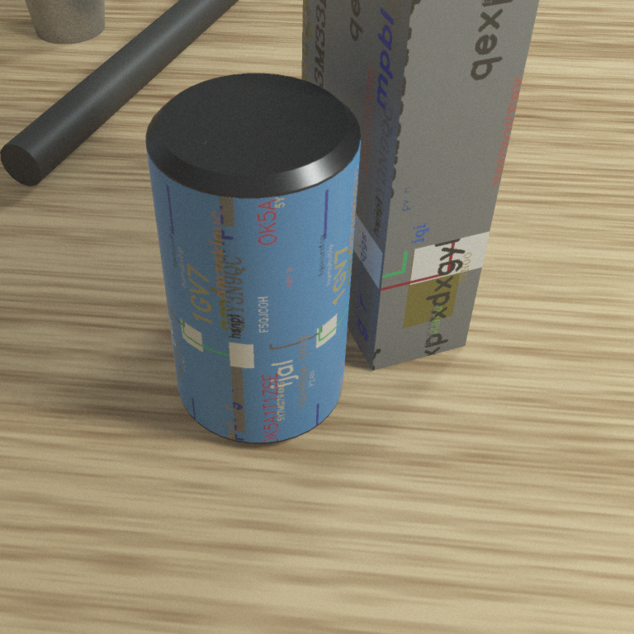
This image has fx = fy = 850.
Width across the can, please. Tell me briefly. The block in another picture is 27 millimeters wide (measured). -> The width across the can works out to 62 millimeters.
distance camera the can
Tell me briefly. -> Along the camera's viewing axis, the can is 252 millimeters out.
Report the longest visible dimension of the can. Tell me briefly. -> The span of the can along its longest direction is 132 millimeters.
